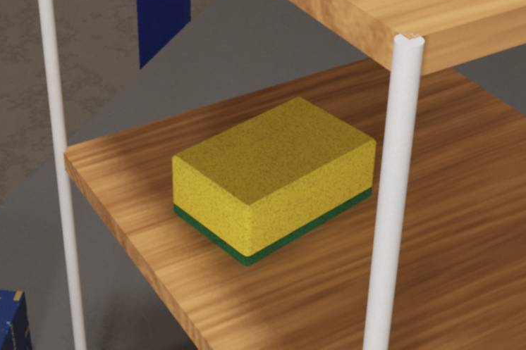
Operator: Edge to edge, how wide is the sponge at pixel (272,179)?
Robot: ~73 mm
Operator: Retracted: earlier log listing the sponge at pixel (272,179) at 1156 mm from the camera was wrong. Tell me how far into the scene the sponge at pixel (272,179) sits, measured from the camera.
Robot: ~534 mm
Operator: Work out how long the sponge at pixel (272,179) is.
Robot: ~109 mm
